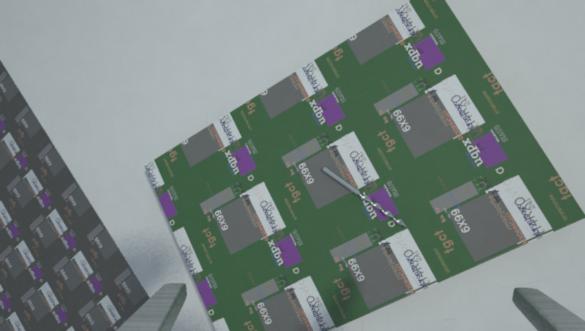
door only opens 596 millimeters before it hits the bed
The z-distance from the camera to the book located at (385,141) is 223 millimeters.
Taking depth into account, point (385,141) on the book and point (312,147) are 45 millimeters apart.
